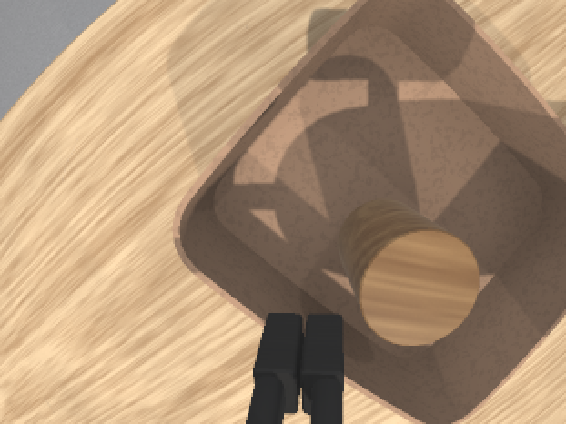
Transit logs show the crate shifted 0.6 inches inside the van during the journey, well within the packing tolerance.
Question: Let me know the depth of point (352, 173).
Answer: Somewhere near 8 inches.

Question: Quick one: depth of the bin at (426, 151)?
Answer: 7.9 inches or so.

